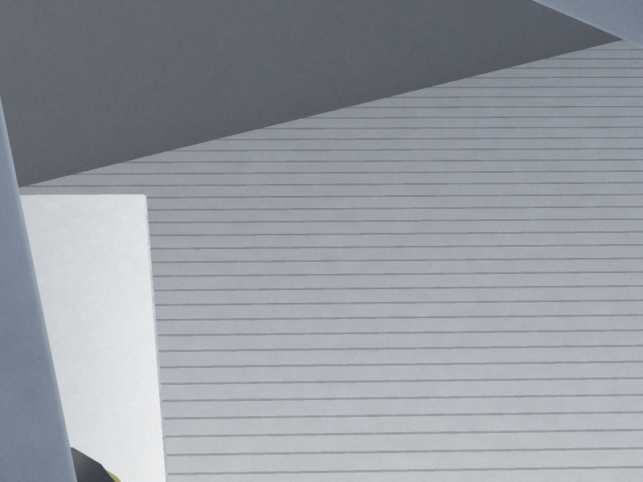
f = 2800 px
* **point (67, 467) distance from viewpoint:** 1.39m.
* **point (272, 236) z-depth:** 4.43m.
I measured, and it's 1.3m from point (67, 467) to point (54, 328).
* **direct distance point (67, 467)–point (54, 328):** 1.3m.
